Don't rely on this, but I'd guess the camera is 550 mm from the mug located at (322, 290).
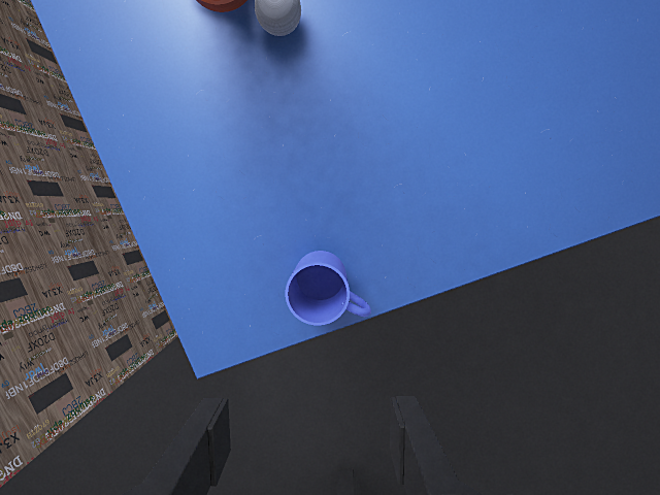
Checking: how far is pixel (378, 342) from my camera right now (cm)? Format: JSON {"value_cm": 142}
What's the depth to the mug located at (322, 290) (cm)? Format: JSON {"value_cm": 47.7}
